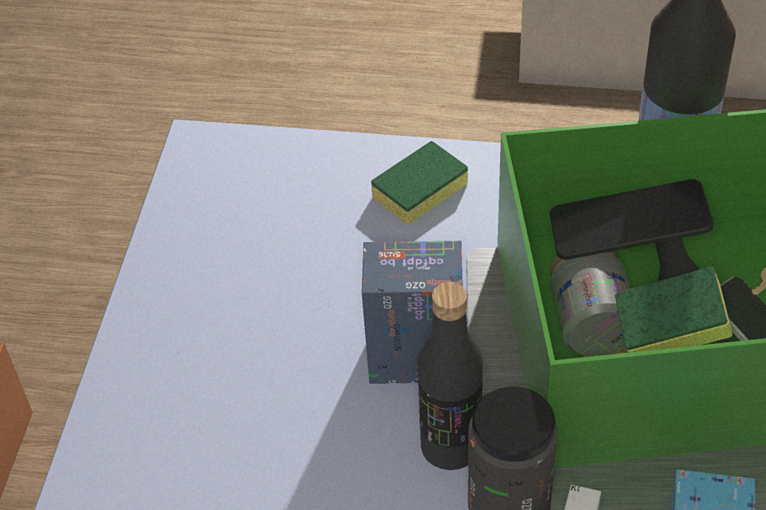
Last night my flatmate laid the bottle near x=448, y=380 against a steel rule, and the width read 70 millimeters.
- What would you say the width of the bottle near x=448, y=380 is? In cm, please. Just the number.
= 7
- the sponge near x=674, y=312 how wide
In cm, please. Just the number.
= 8
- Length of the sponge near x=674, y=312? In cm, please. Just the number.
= 12
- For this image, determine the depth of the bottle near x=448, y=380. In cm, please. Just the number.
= 148
